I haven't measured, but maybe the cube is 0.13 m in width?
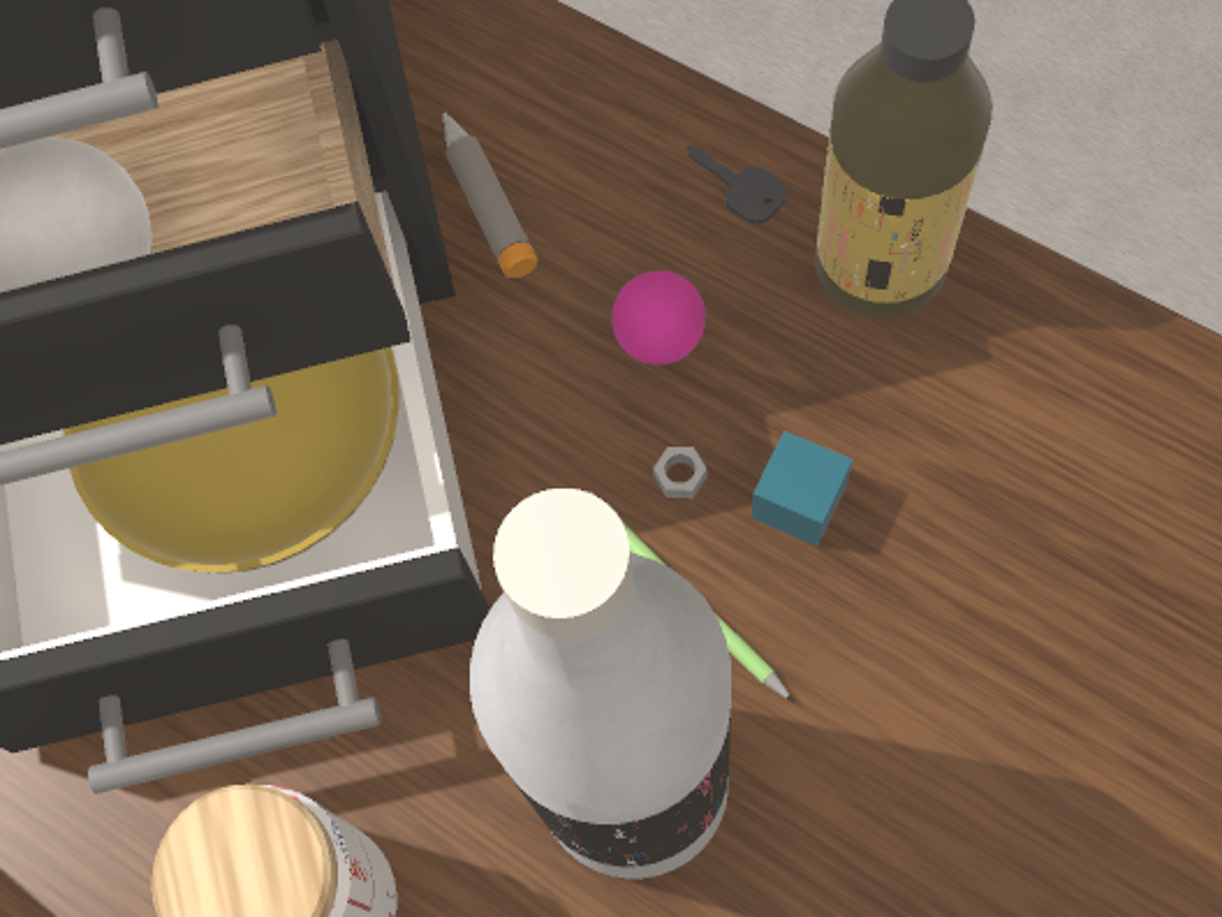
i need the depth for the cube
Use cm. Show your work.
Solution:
Physical size ≈ 3.1 cm
Edge pixels: (765, 472), (837, 504)
Size in the image = √((837 - 765)² + (504 - 472)²) = 79 px
Focal length ≈ 1570 px
Depth = focal length · physical size / size in the image = 1570 · 3.1 / 79 = 61.6 cm
